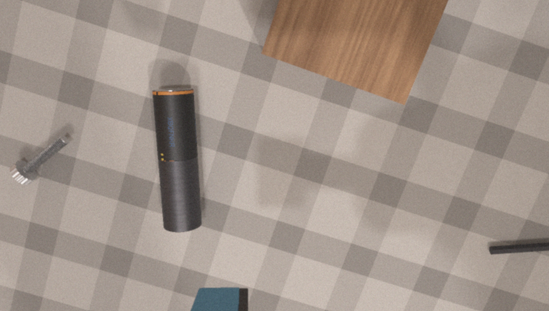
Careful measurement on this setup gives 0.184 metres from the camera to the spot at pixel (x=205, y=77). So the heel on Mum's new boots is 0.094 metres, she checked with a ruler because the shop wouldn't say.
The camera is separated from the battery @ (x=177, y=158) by 0.175 metres.
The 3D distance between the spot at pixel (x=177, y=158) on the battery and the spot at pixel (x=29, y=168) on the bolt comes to 0.067 metres.
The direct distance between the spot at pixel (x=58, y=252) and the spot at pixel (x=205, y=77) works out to 0.108 metres.
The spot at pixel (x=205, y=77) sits 0.184 metres from the camera.
